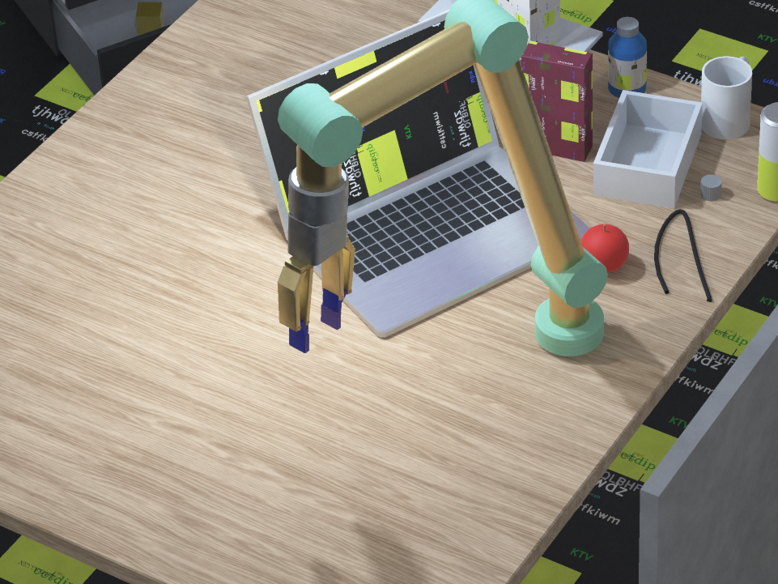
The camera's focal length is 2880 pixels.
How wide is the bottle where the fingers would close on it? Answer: About 5 cm.
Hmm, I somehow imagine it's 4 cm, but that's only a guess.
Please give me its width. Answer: About 5 cm.
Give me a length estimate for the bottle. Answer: About 10 cm.
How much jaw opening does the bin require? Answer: About 12 cm.
